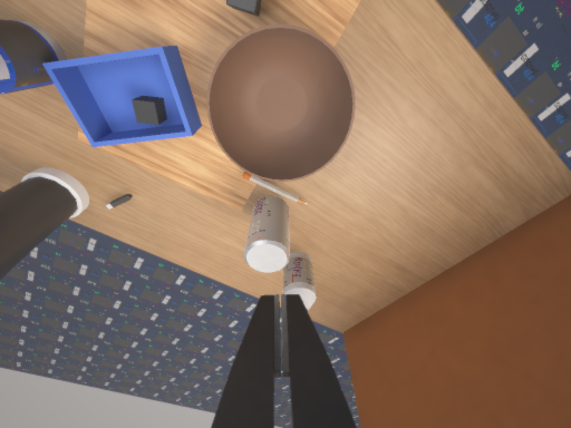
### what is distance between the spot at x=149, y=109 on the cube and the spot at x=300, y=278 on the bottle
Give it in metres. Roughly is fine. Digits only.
0.35

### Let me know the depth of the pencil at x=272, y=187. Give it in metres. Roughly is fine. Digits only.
0.4

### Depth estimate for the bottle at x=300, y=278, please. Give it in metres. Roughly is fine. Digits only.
0.45

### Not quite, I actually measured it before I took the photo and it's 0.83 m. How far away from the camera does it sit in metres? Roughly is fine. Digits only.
0.83

